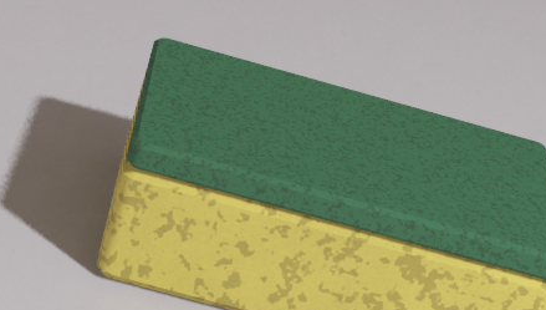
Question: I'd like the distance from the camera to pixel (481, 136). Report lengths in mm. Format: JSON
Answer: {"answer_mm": 380}

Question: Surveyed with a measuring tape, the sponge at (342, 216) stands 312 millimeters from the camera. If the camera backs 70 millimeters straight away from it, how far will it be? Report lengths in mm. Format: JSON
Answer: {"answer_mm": 382}

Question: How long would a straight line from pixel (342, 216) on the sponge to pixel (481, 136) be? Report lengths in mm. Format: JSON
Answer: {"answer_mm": 62}

